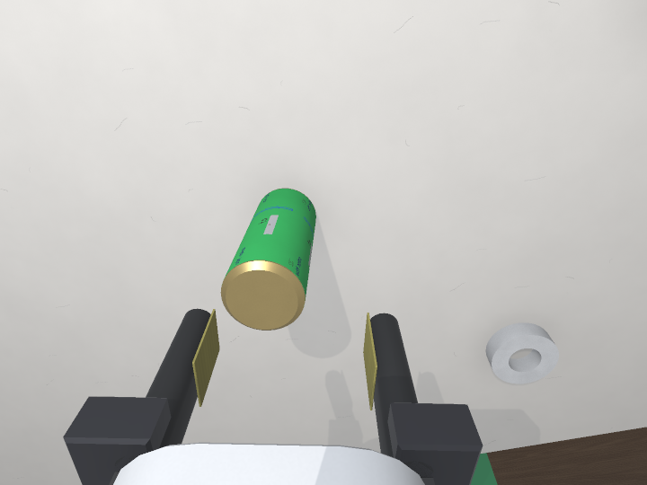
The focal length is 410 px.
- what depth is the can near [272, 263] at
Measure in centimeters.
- It's 24.5 centimeters away.
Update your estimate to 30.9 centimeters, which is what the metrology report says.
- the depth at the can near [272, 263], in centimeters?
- That's given as 30.9 centimeters.
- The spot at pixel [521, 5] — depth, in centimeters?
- The camera is 36.7 centimeters from the spot at pixel [521, 5].
